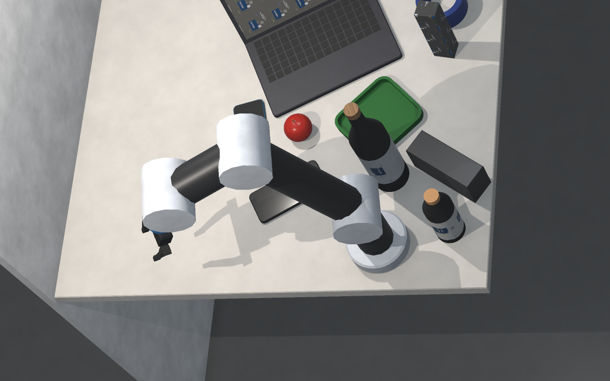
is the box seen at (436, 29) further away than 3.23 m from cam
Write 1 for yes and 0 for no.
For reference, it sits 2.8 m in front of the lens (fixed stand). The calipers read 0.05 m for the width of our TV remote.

0

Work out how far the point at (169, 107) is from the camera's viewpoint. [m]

3

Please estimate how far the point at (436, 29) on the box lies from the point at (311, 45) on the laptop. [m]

0.25

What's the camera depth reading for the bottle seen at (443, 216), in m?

2.67

